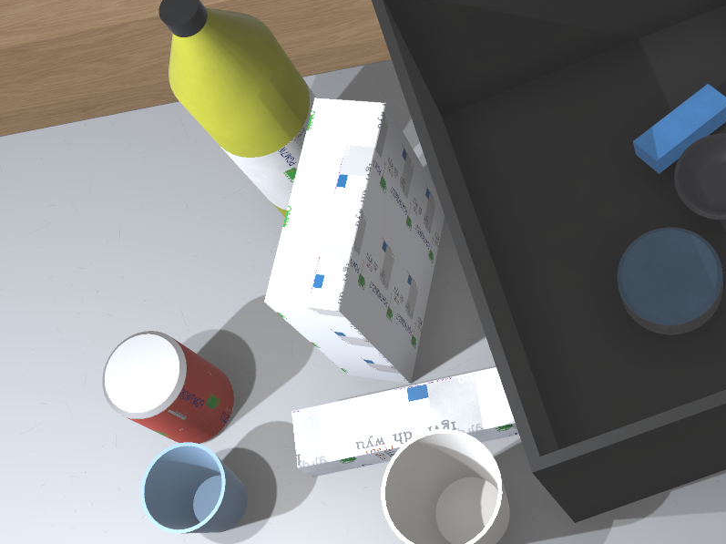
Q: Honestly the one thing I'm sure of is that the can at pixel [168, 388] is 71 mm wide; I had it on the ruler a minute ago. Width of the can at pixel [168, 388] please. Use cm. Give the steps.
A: Actual size = 7.1 cm (your figure)
There's nothing to calculate: the width is 7.1 cm.
